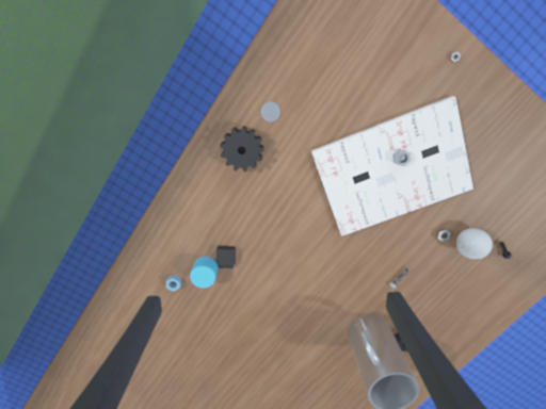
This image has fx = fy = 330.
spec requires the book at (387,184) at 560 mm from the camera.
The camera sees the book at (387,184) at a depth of 442 mm.
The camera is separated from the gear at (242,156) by 411 mm.
